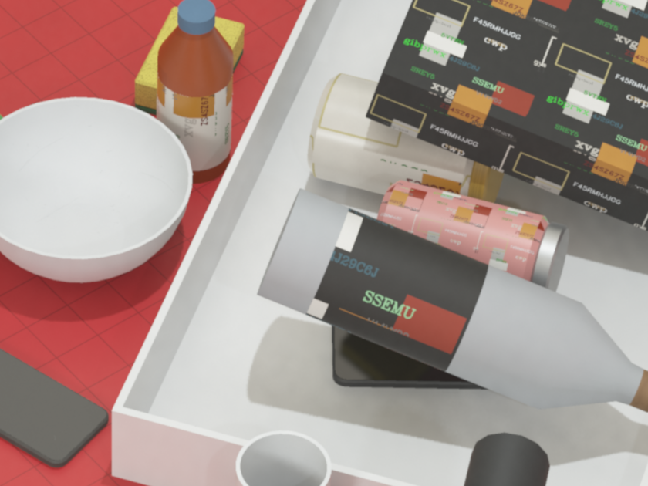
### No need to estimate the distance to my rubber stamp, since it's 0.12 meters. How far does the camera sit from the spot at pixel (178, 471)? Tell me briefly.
Roughly 3.11 meters from the viewpoint.

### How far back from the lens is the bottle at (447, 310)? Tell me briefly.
Approximately 3.09 meters.

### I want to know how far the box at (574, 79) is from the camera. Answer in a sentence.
I'd say 3.26 meters.

